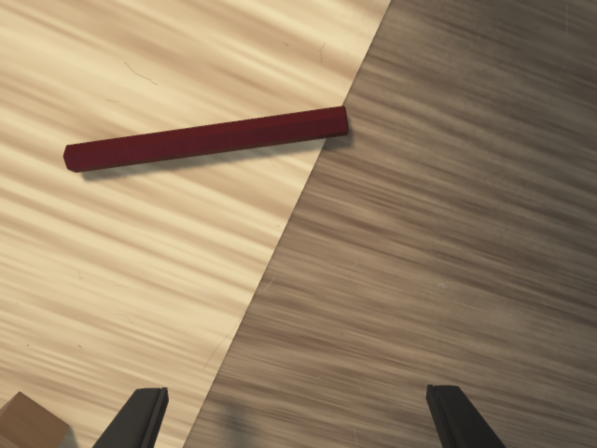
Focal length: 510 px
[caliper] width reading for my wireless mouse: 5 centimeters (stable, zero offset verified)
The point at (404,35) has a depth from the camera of 14 centimeters.
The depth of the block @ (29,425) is 19 centimeters.
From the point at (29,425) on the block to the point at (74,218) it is 8 centimeters.
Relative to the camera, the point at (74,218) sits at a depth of 16 centimeters.
